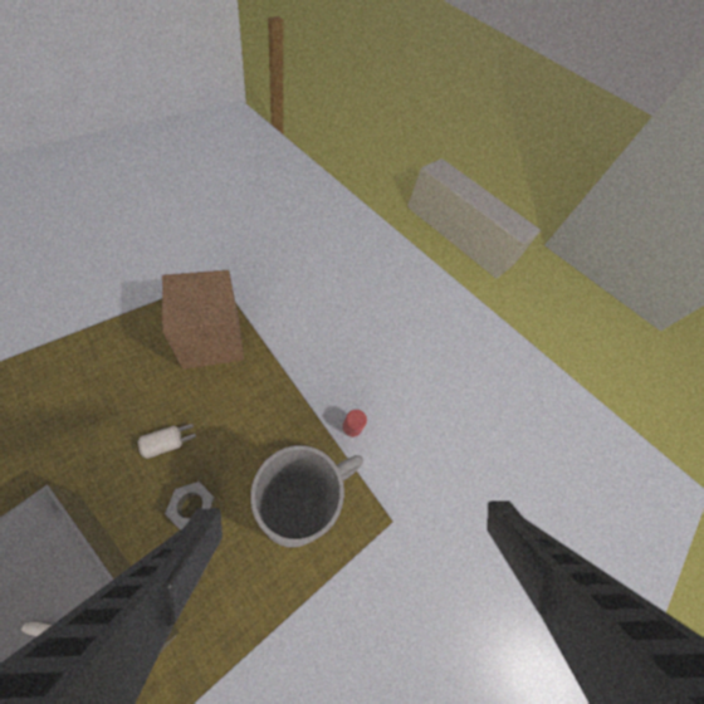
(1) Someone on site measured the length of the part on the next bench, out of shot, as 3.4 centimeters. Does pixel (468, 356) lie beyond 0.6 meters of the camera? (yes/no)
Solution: no
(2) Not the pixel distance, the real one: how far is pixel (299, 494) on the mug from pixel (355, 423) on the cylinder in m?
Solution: 0.098 meters
